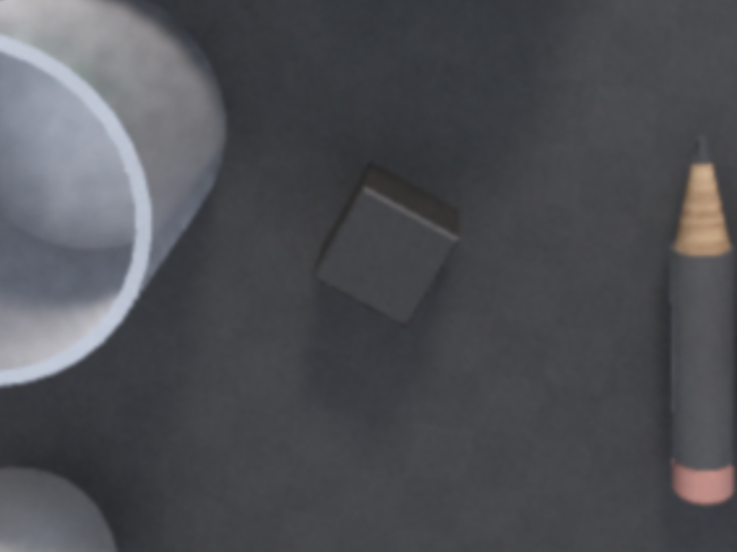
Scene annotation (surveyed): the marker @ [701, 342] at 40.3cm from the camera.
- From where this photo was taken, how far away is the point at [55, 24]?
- 32.4cm
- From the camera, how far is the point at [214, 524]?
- 45.9cm
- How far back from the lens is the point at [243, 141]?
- 41.1cm
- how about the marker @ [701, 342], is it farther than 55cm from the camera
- no
